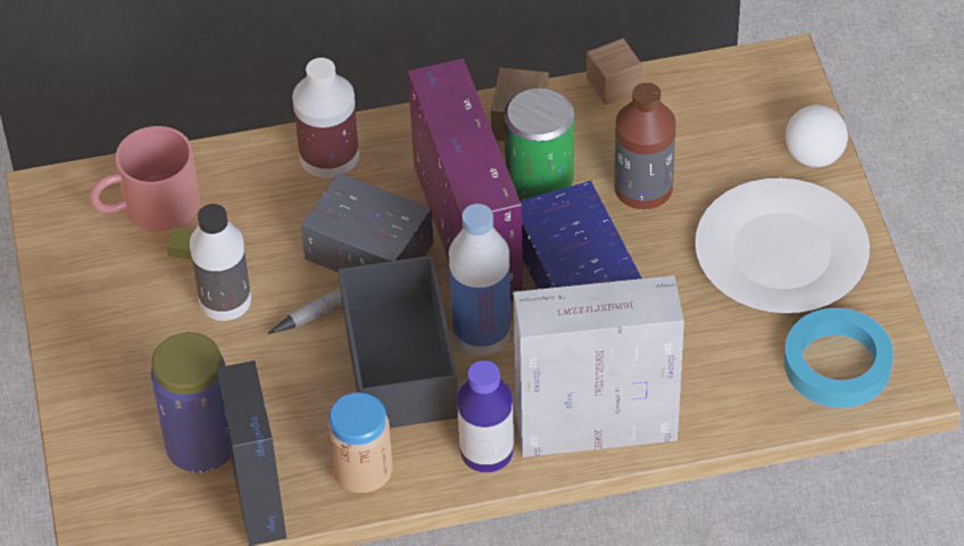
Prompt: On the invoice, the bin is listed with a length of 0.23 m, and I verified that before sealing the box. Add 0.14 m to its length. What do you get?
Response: 0.37 m.

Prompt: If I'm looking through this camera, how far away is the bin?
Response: About 3.8 m.

